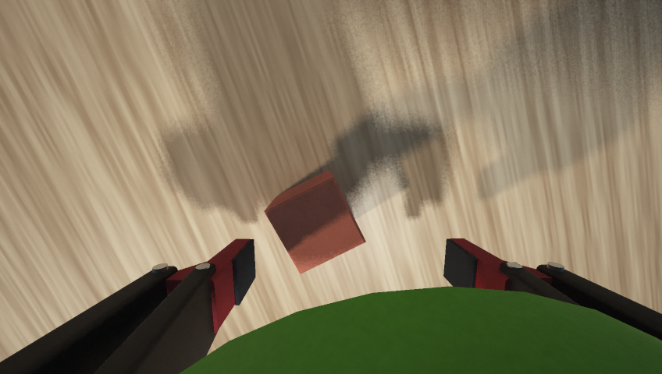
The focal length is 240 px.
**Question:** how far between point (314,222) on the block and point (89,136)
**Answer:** 15.3 centimeters.

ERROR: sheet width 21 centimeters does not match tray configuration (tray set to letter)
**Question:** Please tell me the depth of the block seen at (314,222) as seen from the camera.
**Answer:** 12.3 centimeters.

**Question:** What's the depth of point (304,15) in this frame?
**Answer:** 14.2 centimeters.

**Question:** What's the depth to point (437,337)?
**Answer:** 1.6 centimeters.

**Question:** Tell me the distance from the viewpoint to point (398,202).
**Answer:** 16.6 centimeters.

